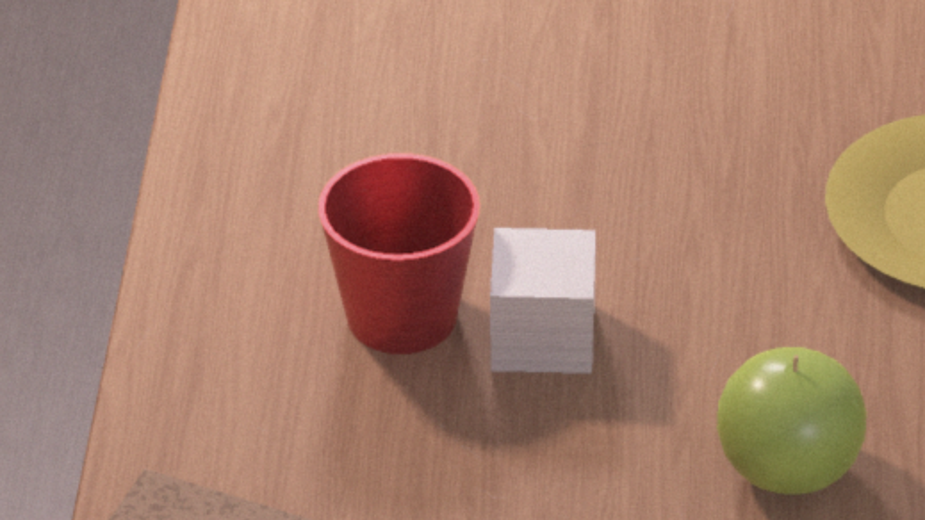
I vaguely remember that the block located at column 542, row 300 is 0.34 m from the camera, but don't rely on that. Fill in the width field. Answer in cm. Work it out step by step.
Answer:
Distance ≈ 221.1 cm
Edges: (490, 299), (592, 301)
Size in pixels = √((592 − 490)² + (301 − 299)²) = 102 px
Focal length ≈ 4020 px
Physical size = distance × size in pixels ÷ focal length = 221.1 × 102 ÷ 4020 = 5.6 cm
